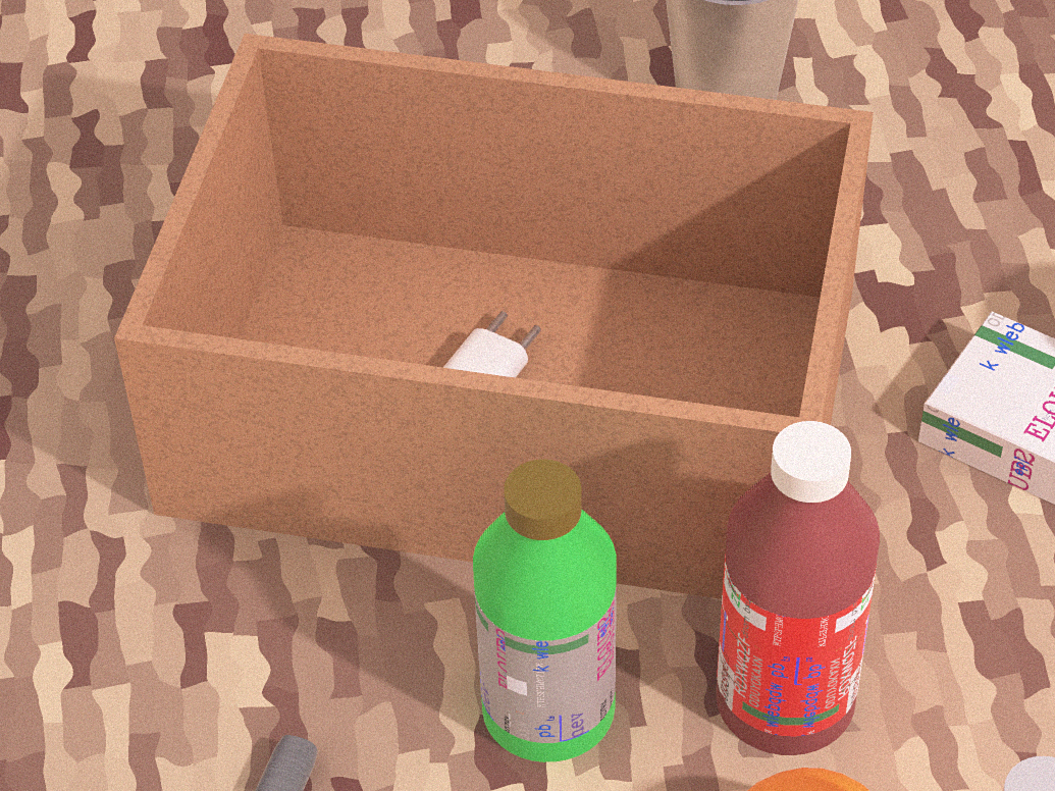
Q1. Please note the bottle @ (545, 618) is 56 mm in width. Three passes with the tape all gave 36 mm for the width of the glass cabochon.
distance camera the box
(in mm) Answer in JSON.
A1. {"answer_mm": 1123}

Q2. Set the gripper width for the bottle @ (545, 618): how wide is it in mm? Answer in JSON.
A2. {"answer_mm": 56}

